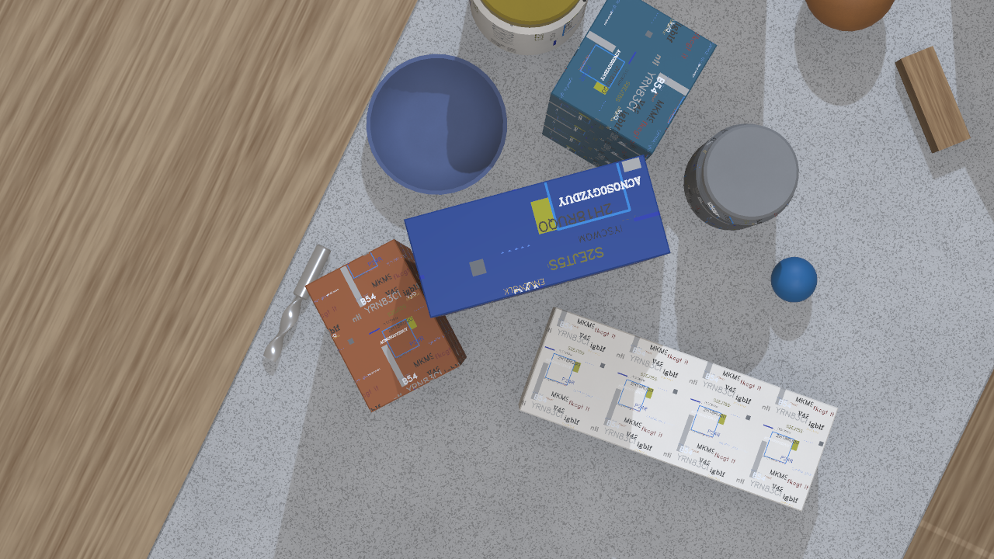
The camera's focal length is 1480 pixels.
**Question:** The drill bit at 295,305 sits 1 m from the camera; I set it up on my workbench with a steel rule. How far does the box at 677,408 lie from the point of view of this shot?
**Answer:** around 0.944 m

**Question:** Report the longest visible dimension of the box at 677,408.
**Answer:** around 0.192 m

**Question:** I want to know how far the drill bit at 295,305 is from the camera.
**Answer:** 1 m

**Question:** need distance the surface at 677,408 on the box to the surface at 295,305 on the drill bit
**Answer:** around 0.265 m

